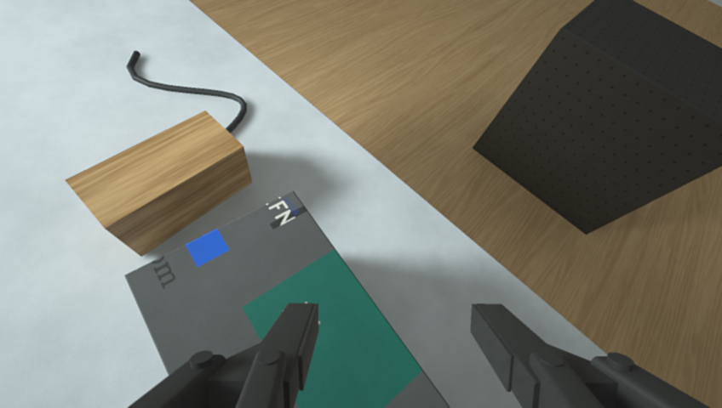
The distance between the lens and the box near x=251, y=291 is 13.3 cm.
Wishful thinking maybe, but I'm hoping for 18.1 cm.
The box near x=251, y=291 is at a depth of 13.3 cm.
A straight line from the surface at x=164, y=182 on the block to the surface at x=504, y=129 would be 124.6 cm long.
